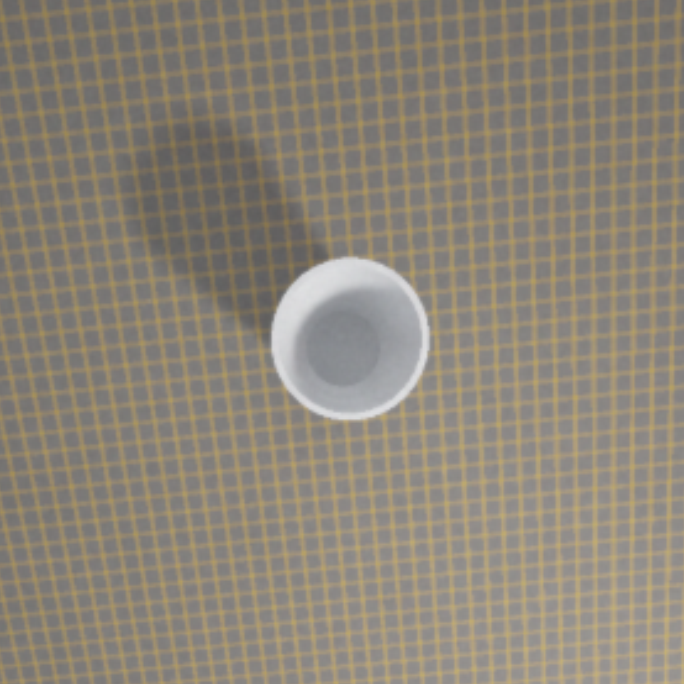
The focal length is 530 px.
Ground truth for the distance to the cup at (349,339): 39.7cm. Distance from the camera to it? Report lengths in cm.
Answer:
39.7
